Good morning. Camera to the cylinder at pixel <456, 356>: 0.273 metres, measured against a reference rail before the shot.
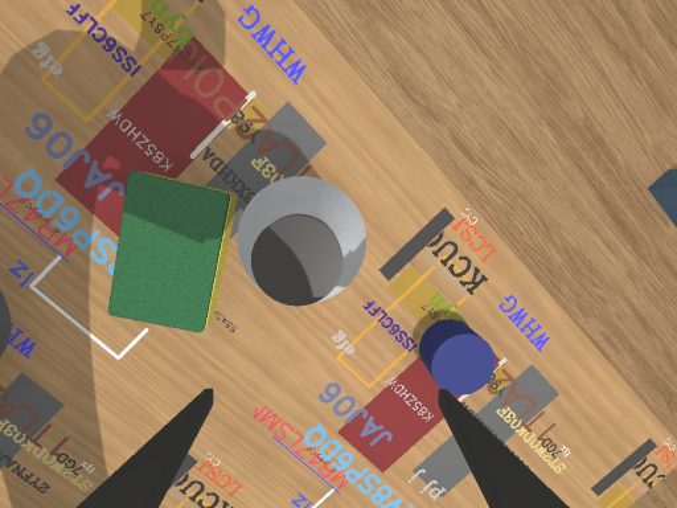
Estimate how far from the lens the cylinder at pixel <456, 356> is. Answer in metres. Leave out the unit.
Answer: 0.273
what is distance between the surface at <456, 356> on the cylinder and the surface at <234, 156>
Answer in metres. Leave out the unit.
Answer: 0.231
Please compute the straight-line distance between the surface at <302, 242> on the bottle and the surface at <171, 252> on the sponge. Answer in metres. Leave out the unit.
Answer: 0.17
